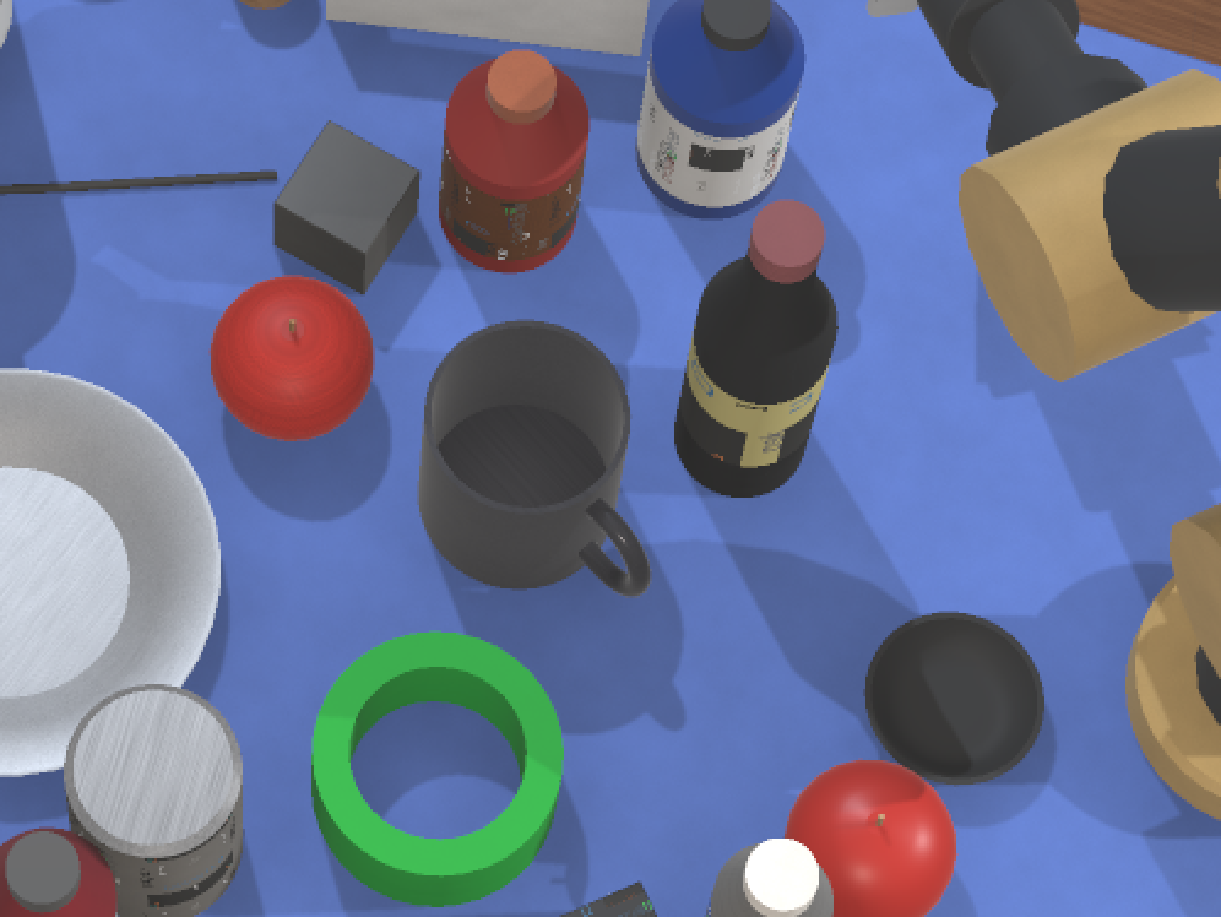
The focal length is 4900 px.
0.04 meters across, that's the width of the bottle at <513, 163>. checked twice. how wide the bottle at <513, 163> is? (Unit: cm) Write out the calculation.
Actual span = 4.0 cm (as stated)
No estimate is needed, so the answer is 4.0 cm.
